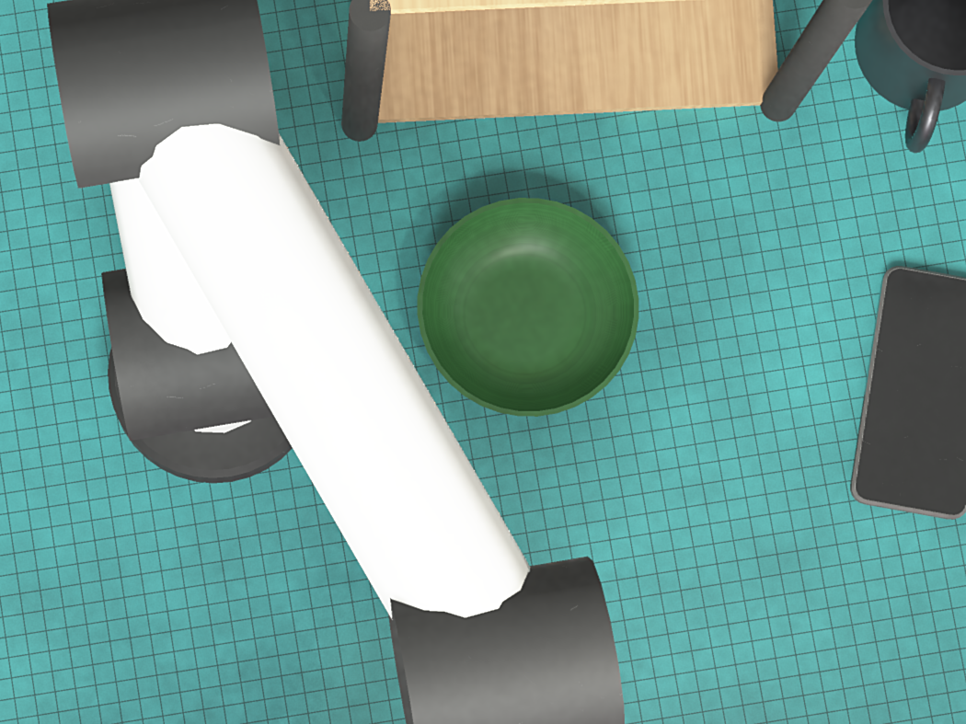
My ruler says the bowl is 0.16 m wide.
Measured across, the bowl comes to 0.16 m.
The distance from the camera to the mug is 2.19 m.
